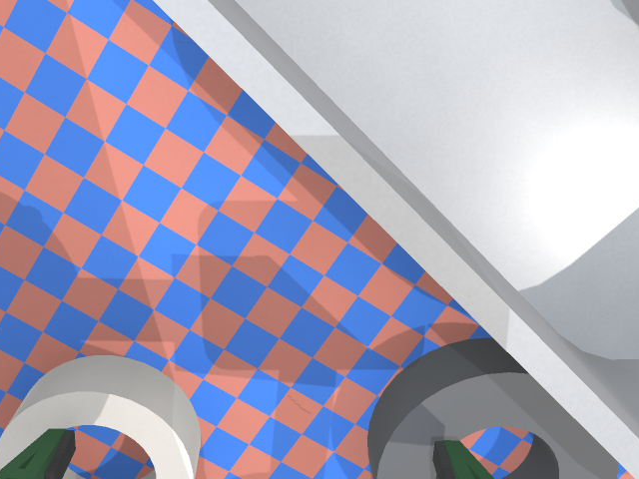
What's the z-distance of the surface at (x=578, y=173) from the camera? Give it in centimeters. 17.7
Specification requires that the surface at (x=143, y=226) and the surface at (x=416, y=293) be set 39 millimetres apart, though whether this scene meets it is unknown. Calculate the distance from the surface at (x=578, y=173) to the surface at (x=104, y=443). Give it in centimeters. 14.5
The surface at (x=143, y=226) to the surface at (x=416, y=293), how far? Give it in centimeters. 7.3
